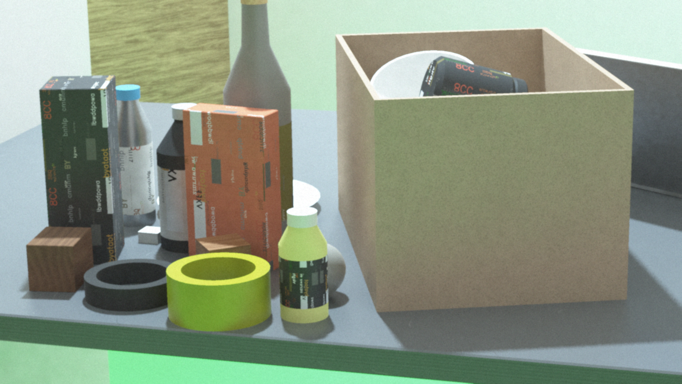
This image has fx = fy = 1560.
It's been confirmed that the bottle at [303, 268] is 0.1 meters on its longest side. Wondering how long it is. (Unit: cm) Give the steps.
True span ≈ 10.0 cm (given)
There's nothing to calculate: the length is 10.0 cm.
